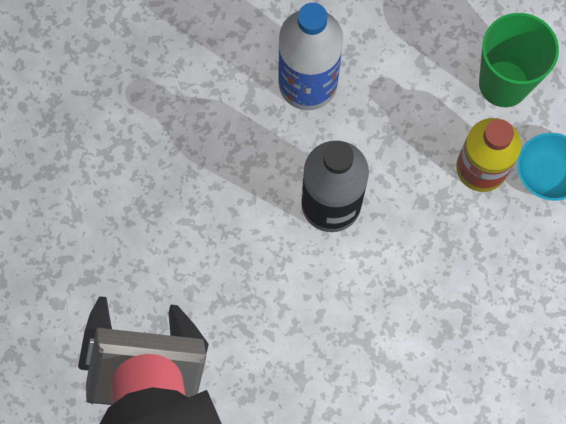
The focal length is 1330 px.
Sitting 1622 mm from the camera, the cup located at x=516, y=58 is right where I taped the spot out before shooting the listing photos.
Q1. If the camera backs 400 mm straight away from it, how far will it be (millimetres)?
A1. 2022

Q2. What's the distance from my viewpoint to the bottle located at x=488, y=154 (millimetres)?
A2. 1498

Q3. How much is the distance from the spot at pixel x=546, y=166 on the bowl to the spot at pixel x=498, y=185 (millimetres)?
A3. 65

